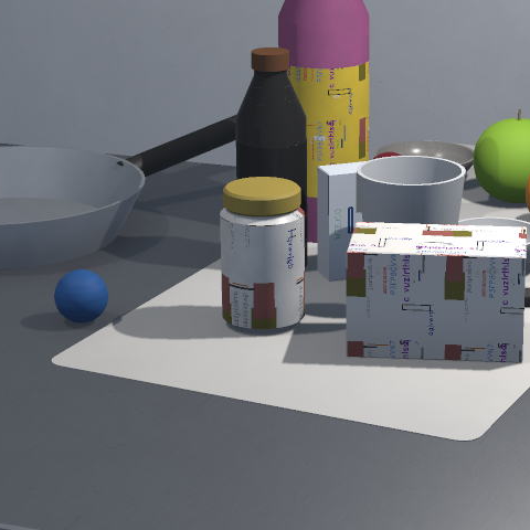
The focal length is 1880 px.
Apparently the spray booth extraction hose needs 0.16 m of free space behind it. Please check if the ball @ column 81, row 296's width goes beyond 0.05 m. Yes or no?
No.
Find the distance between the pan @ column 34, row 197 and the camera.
Looks like 1.7 m.
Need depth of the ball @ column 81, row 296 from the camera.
The camera is 1.38 m from the ball @ column 81, row 296.
